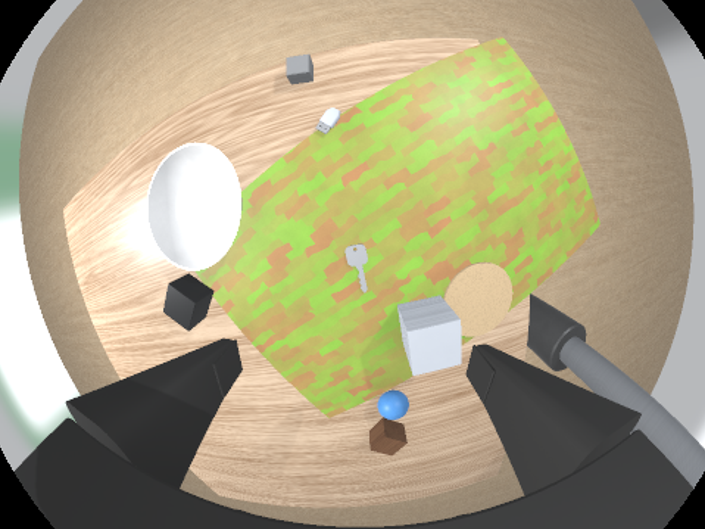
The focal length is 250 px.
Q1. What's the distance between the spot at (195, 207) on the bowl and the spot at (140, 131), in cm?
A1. about 155 centimeters

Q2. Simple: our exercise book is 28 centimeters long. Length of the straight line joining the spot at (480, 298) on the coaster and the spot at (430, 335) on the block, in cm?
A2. about 10.5 centimeters

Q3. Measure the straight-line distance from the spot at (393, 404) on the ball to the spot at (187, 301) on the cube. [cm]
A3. about 28.1 centimeters

